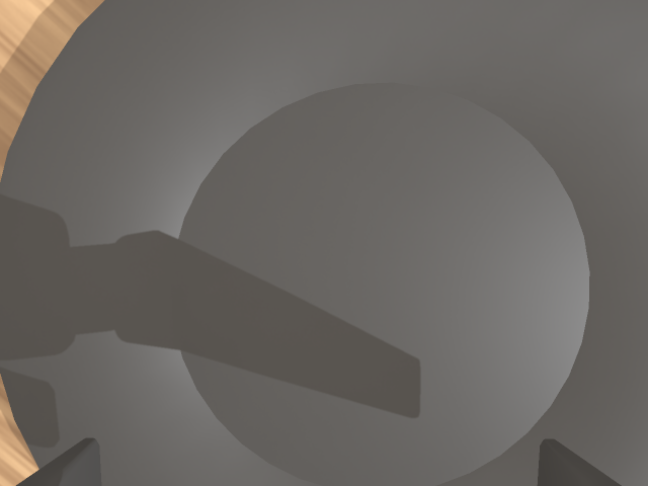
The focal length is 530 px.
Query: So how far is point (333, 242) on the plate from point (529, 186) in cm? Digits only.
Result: 5.2
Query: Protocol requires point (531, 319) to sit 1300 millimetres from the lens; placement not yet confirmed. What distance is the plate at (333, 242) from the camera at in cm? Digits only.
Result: 13.8
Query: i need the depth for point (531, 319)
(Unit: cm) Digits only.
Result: 14
